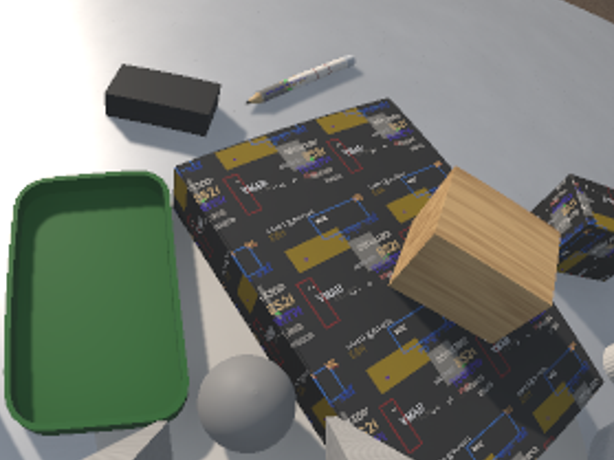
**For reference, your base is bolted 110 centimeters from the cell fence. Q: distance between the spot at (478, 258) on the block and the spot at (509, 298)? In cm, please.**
Approx. 2.6 centimeters

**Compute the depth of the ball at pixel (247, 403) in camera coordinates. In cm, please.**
Approx. 18.2 centimeters

